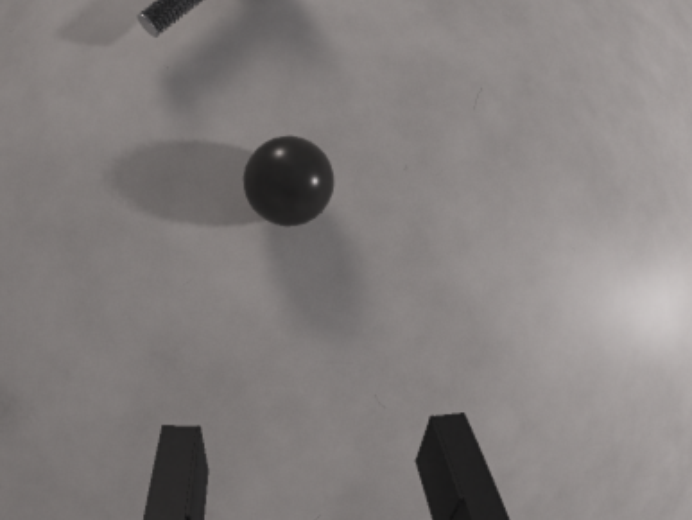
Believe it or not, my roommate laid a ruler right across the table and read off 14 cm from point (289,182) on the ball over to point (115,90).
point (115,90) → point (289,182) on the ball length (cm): 14
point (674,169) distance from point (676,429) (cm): 22.1
